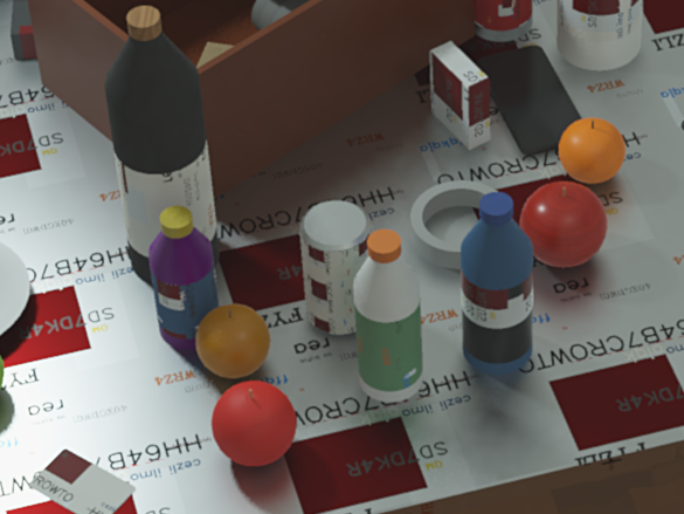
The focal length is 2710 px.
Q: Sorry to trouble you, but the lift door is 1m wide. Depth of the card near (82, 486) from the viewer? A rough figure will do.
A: 2.5m
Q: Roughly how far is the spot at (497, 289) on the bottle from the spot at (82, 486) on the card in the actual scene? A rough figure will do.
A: 0.4m
